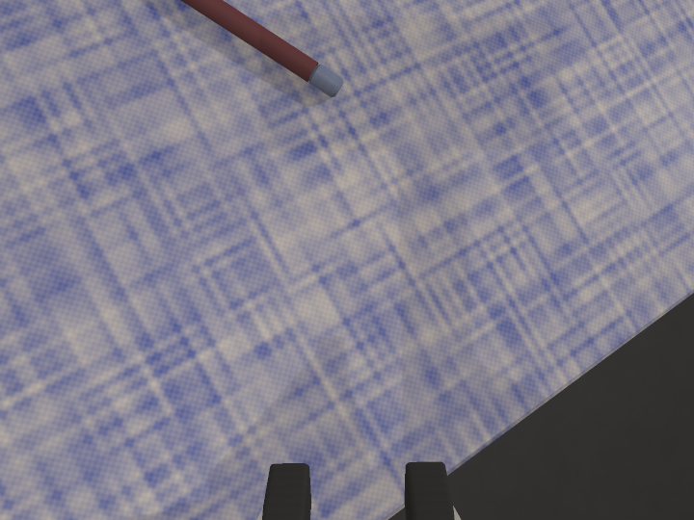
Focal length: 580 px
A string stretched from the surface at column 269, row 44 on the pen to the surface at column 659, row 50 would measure 170 millimeters.
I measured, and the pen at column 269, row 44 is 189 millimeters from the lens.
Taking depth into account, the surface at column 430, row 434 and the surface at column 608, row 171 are 121 millimeters apart.
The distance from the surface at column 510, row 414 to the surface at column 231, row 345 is 95 millimeters.
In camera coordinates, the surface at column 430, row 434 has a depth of 186 millimeters.
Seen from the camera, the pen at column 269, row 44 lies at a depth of 189 millimeters.
